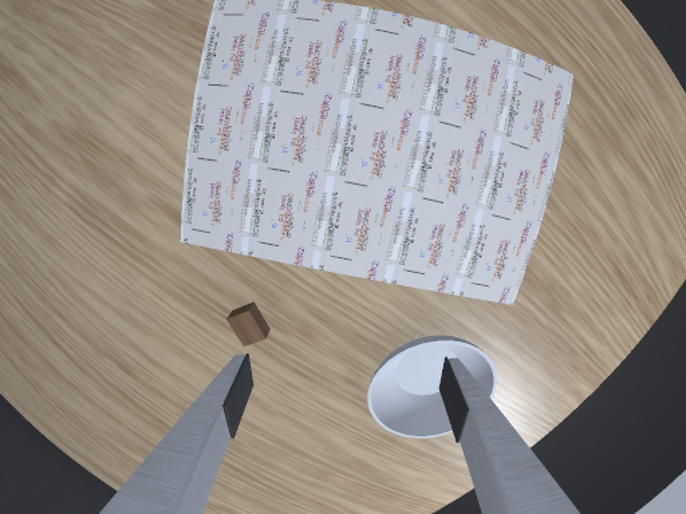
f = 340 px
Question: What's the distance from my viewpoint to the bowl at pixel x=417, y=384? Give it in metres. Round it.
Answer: about 0.31 meters

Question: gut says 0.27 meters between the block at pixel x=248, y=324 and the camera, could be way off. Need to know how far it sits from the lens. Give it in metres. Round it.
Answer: about 0.28 meters

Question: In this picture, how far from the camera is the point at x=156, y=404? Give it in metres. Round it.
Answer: about 0.34 meters

